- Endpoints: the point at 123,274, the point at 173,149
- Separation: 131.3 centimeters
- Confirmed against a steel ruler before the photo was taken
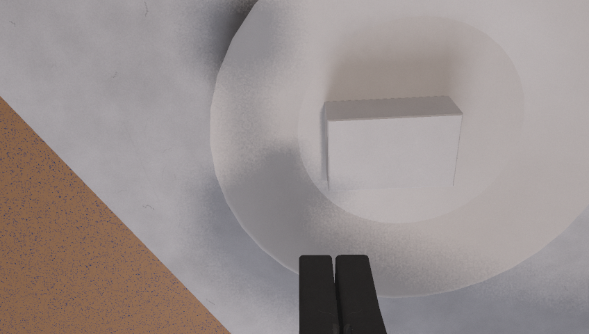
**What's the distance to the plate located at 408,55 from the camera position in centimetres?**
31.9

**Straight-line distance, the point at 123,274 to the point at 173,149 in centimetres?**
131.3

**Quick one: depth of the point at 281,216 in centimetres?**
36.9

